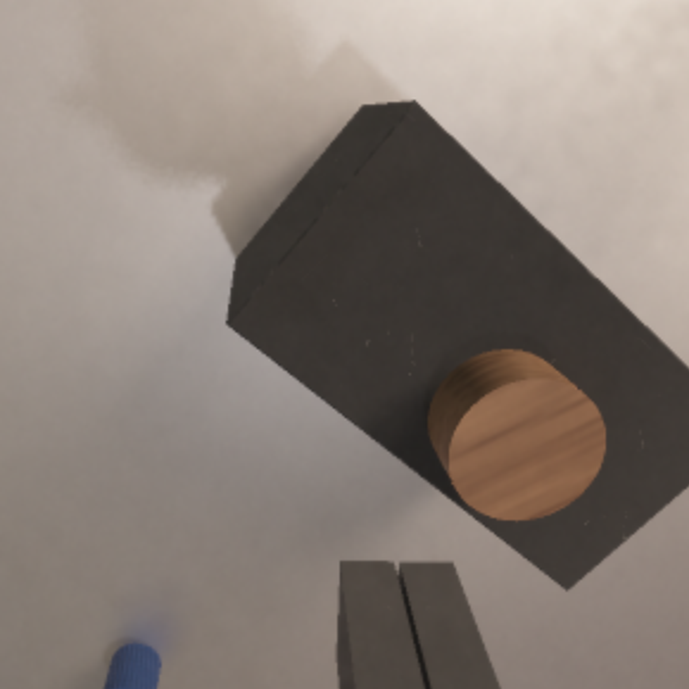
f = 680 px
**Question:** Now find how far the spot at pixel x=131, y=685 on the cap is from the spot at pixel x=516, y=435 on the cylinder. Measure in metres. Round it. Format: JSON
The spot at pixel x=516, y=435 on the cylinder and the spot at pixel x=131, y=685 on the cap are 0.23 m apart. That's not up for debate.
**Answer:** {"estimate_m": 0.23}

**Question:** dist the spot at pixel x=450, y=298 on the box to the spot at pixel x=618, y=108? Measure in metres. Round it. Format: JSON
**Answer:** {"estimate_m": 0.14}

